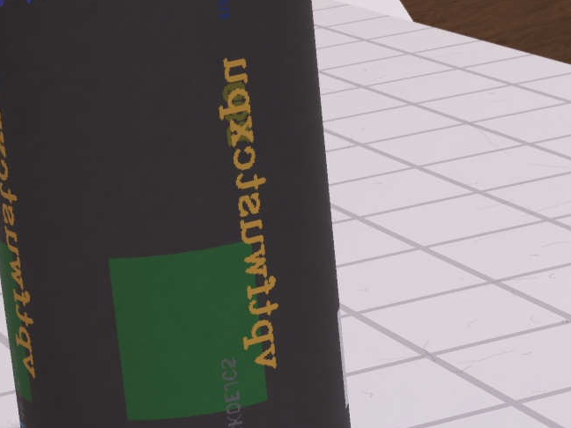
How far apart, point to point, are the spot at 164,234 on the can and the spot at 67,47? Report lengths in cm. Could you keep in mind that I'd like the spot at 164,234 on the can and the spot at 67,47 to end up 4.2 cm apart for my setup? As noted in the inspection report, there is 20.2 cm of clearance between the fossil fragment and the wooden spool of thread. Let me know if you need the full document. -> about 3.8 cm
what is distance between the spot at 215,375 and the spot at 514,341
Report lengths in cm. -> about 14.8 cm
